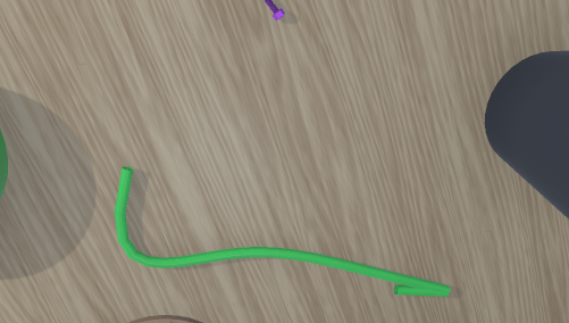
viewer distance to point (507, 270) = 34.2 cm
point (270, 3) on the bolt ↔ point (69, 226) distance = 14.5 cm
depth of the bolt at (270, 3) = 27.1 cm
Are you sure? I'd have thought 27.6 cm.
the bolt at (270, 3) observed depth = 27.1 cm
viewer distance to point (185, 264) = 29.8 cm
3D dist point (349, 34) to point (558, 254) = 17.4 cm
